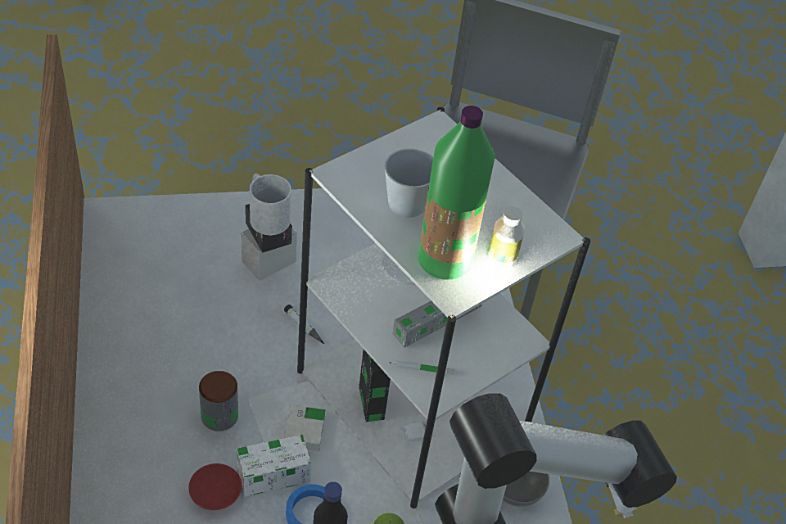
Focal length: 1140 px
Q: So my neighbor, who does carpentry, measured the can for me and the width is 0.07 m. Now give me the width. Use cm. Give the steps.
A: Real span = 7.0 cm (from the question)
Answer: 7.0 cm
